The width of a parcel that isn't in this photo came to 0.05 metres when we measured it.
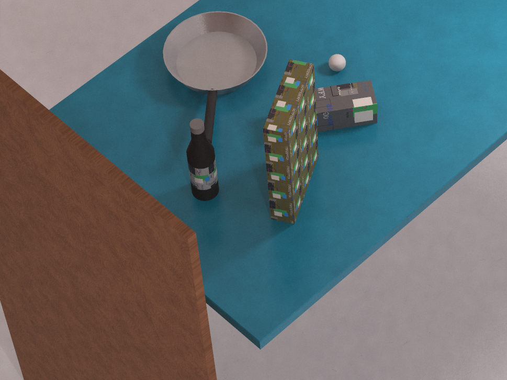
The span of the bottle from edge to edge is 0.06 metres.
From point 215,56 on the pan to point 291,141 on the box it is 0.57 metres.
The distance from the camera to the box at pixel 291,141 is 3.84 metres.
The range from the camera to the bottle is 3.98 metres.
